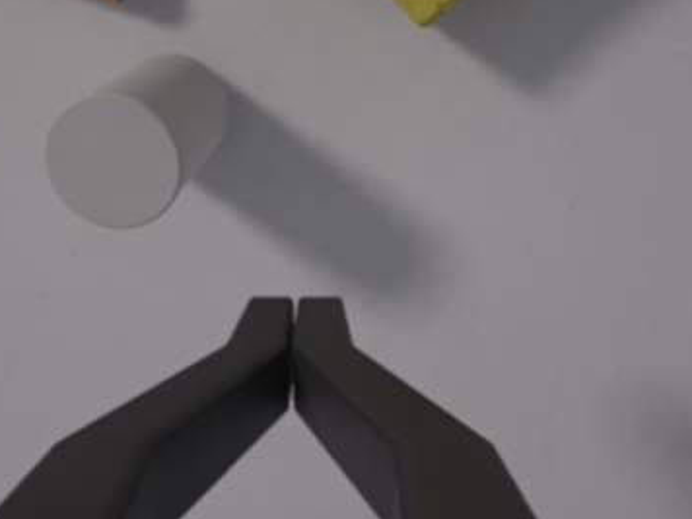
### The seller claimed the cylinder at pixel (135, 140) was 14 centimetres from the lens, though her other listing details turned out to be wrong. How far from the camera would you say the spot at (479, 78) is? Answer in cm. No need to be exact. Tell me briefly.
About 23 centimetres from the camera.

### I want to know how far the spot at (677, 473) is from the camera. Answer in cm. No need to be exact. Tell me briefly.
Close to 27 centimetres.

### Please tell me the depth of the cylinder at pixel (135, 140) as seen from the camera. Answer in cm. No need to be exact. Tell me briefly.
About 18 centimetres from the camera.

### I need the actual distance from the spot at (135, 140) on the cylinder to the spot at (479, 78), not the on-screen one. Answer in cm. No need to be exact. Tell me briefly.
Roughly 10 centimetres in a straight line.

